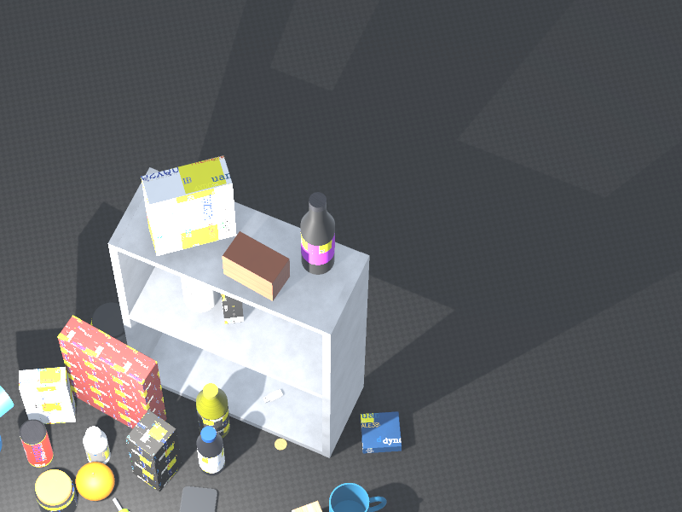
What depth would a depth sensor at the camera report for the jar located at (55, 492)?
roughly 432 cm
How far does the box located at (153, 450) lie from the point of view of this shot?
roughly 426 cm
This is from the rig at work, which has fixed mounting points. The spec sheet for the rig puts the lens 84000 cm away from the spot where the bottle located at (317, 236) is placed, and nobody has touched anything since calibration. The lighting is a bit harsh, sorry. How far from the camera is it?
84000 cm can't be right. It looks like about 384 cm.
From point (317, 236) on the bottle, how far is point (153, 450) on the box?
roughly 66 cm
